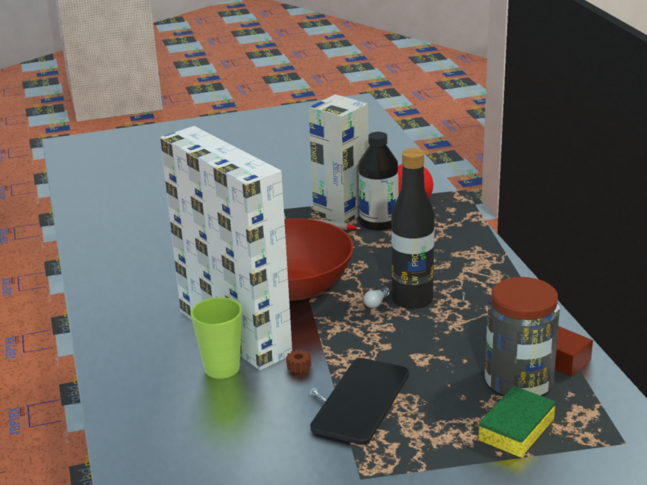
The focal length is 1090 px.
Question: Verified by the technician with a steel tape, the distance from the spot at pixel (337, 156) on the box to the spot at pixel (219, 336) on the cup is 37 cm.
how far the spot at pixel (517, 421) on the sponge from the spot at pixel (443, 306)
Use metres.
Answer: 0.25

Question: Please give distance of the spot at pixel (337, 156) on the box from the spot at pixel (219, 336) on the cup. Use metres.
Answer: 0.37

